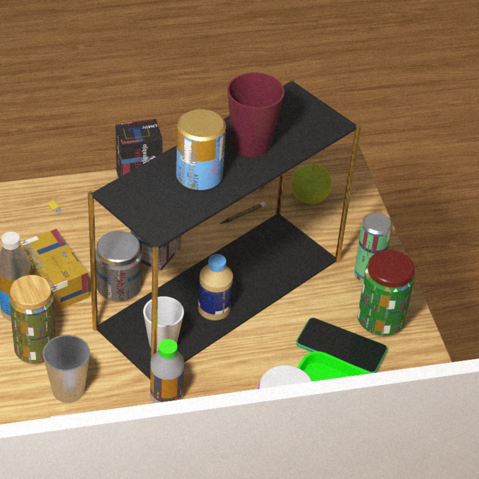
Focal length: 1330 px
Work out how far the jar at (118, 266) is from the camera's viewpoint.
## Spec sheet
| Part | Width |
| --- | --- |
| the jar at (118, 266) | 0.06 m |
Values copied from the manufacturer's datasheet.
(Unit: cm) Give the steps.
Physical size = 6.0 cm (from the question)
Edges: (96, 265), (141, 265)
Size in pixels = 141 - 96 = 45 px
Distance from the camera = focal length * physical size / size in pixels = 1330 * 6.0 / 45 = 177.3 cm
